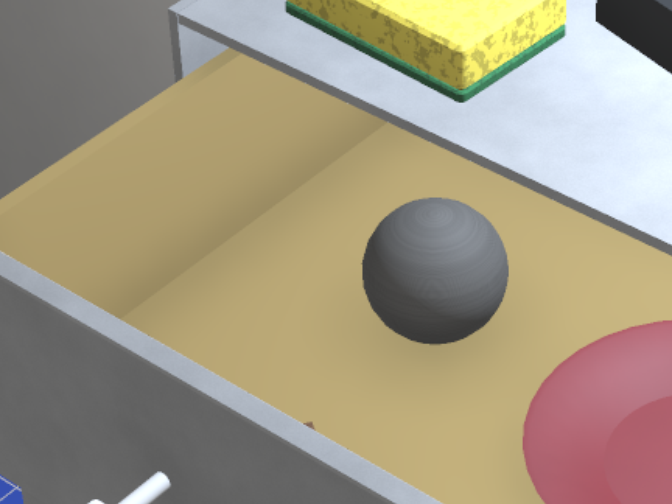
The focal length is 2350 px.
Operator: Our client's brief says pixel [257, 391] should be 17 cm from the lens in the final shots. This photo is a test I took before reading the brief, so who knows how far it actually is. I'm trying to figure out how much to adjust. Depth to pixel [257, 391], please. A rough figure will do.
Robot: 106 cm
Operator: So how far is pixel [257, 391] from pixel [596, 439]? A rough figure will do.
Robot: 16 cm
